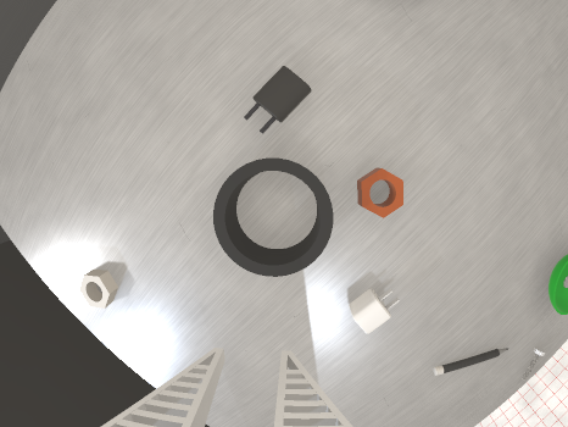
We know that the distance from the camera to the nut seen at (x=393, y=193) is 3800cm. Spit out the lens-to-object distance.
3800cm can't be right. It looks like about 26.9cm.

